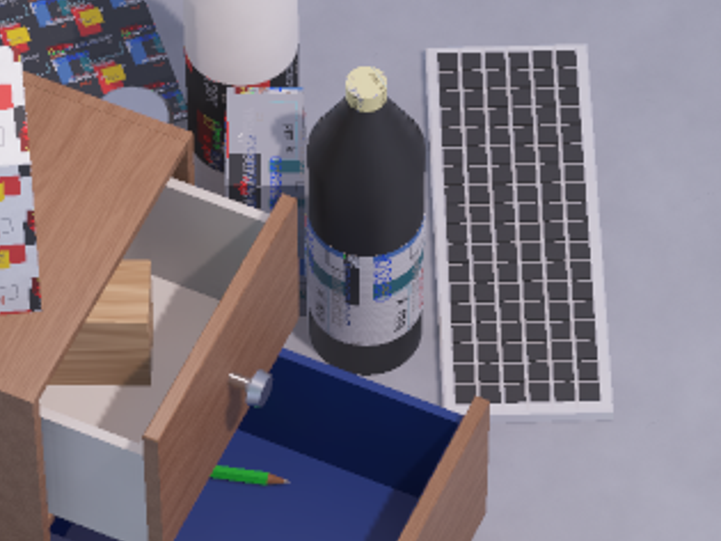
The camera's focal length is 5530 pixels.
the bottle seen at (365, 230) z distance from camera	4.11m
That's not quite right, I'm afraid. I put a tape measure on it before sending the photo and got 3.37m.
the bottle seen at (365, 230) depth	3.37m
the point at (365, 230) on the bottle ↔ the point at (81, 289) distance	0.24m
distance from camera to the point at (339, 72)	3.64m
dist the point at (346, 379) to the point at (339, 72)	0.34m
